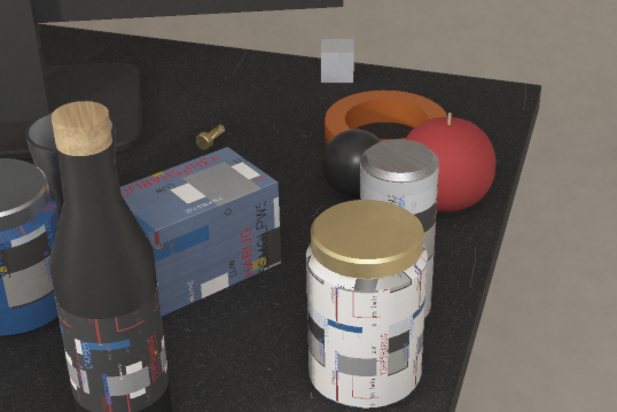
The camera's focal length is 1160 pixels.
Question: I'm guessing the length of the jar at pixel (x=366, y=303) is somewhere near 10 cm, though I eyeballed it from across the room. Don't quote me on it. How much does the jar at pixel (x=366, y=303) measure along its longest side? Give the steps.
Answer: Distance: about 75.6 cm
Edge pixels: (366, 200), (366, 407)
Span in the image = 407 - 200 = 207 px
Real span = distance * span in the image / focal length = 75.6 * 207 / 1160 = 13.5 cm
